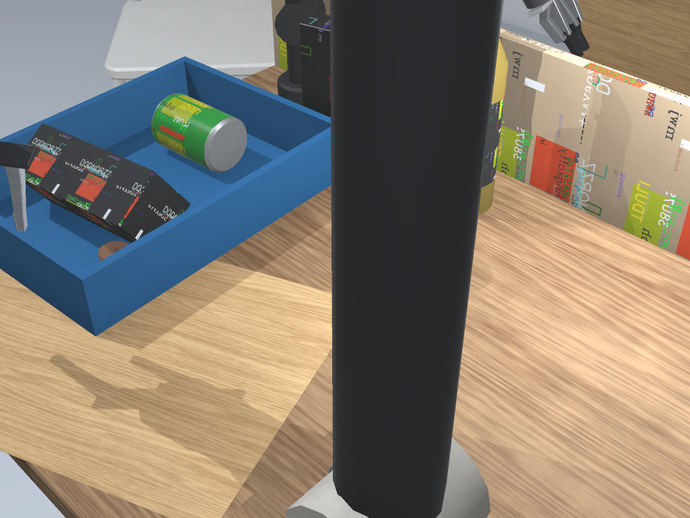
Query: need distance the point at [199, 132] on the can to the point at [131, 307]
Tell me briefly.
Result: approx 27.5 cm
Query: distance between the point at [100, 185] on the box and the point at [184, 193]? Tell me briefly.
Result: That's roughly 16.3 cm.
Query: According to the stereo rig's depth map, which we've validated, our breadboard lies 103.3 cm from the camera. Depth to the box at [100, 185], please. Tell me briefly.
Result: Roughly 99 cm from the viewpoint.
